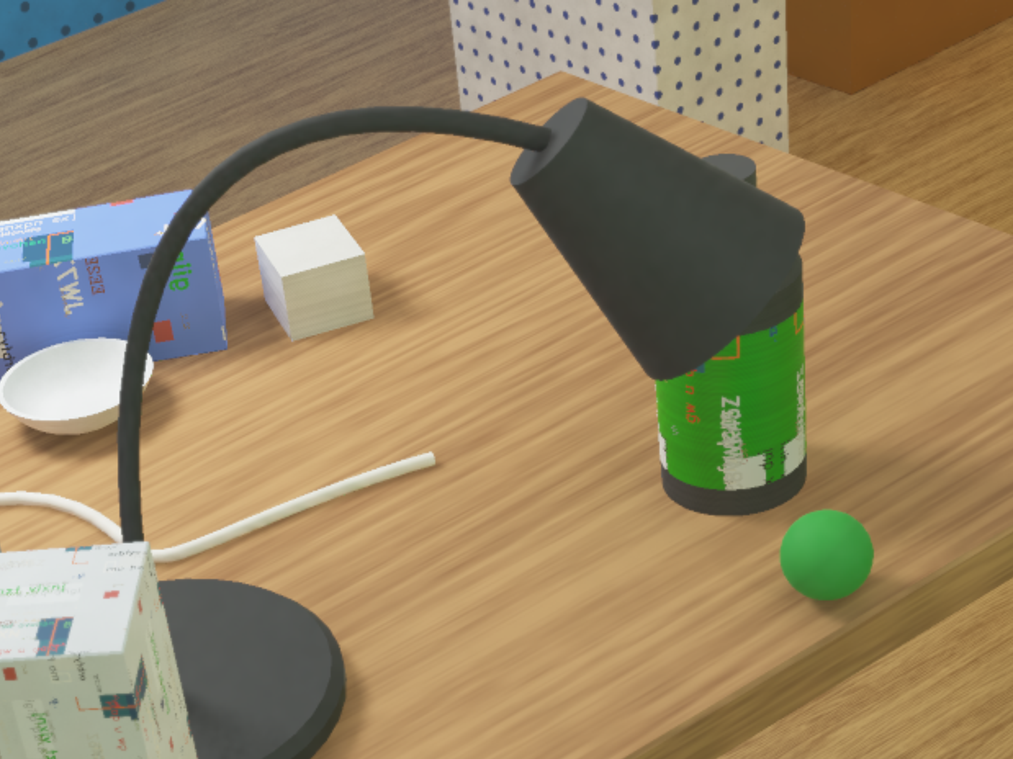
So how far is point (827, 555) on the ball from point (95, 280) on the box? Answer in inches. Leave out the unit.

18

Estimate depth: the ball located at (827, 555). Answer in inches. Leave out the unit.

39

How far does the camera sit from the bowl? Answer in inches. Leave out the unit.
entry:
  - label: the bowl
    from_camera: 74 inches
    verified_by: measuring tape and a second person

74

